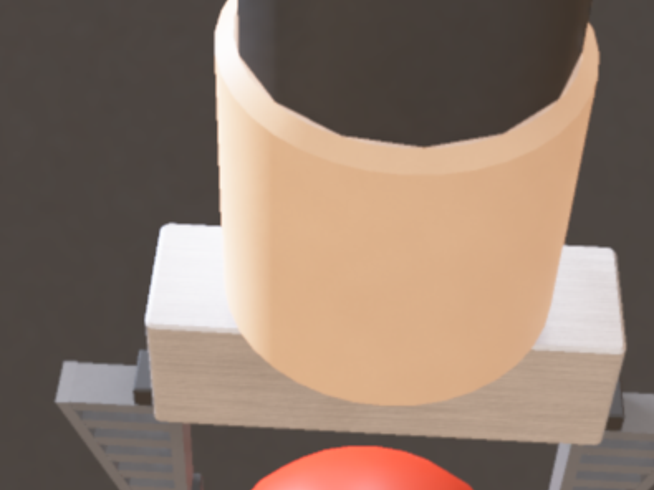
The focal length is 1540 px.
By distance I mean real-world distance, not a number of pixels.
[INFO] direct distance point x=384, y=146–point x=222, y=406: 9.7 cm
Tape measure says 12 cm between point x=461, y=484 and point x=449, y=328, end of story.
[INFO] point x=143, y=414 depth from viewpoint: 32.8 cm
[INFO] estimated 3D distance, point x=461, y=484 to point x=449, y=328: 12 cm
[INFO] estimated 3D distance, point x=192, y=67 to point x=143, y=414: 37.2 cm
